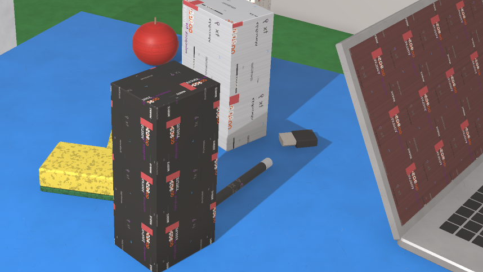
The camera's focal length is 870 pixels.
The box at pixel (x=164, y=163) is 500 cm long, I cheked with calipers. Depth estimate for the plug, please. approximately 108 cm
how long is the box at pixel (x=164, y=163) Roughly 20.1 cm. The 500 cm figure must have the wrong number or unit.
